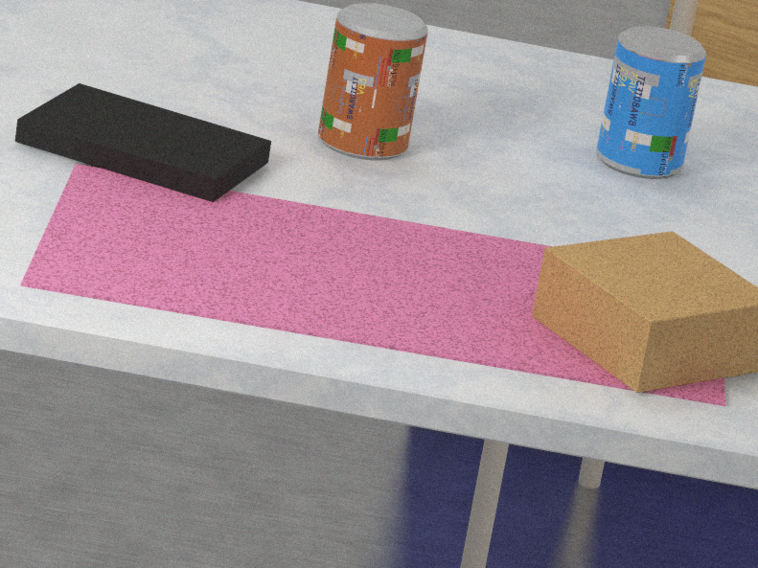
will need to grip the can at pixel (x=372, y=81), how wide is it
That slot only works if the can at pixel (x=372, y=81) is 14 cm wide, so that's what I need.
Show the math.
Distance ~ 251.6 cm
Edge pixels: (326, 74), (417, 89)
Apparent span = sqrt((417 - 326)**2 + (89 - 74)**2) = 92 px
Focal length ~ 3150 px
Real span = distance * apparent span / focal length = 251.6 * 92 / 3150 = 7.3 cm
